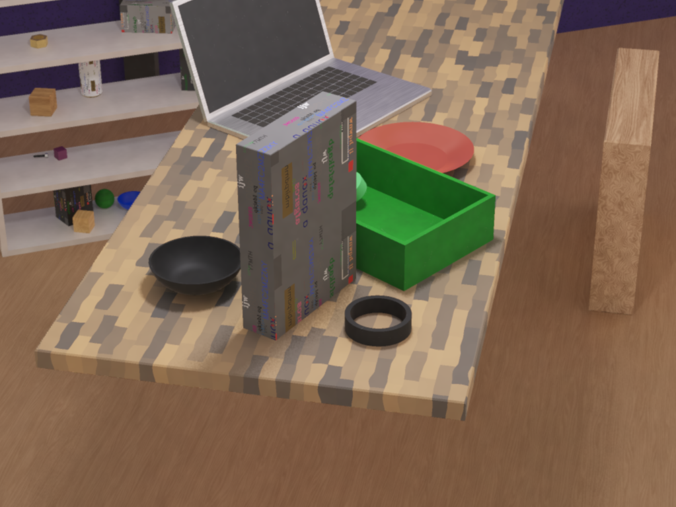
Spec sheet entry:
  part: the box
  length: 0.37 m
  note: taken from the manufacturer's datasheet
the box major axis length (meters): 0.37
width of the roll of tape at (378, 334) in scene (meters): 0.11
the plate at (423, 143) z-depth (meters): 3.26
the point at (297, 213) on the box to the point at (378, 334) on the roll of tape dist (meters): 0.24
